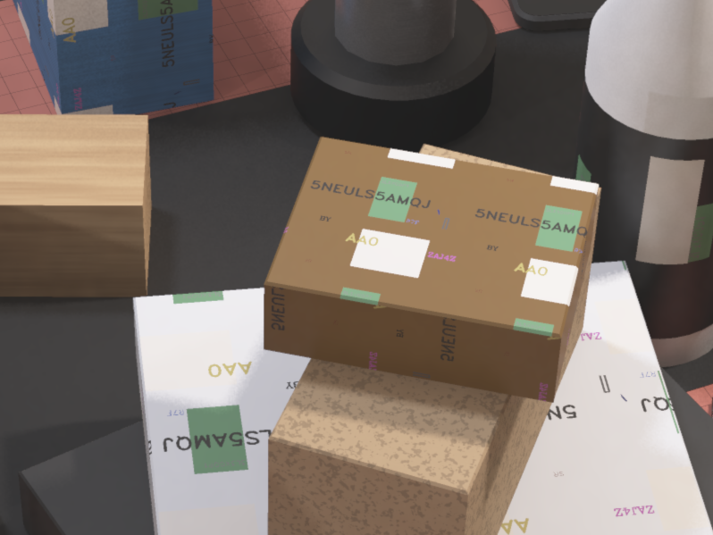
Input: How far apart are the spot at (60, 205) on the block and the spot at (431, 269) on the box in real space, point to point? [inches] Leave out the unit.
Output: 9
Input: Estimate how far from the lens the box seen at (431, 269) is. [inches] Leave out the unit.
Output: 28
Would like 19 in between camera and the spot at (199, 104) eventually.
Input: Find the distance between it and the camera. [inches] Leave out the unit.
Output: 40
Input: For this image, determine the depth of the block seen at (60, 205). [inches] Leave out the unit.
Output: 35
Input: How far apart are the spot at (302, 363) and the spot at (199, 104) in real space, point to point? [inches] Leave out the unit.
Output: 9
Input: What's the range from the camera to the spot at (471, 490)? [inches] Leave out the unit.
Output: 27
